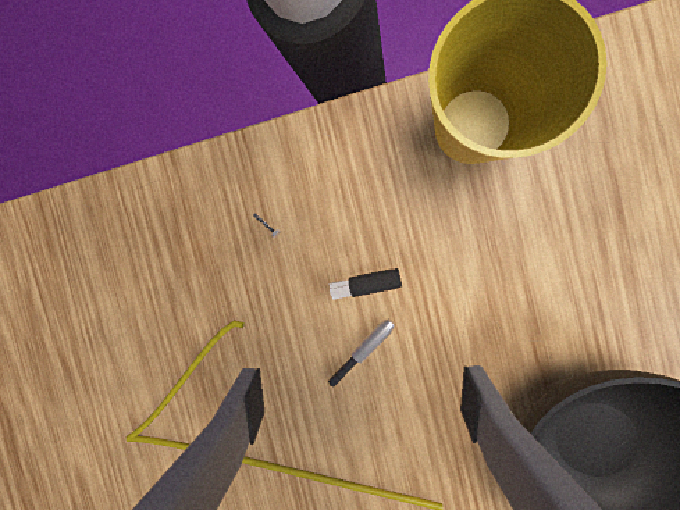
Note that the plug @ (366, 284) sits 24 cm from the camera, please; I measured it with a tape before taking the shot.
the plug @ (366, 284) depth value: 24 cm
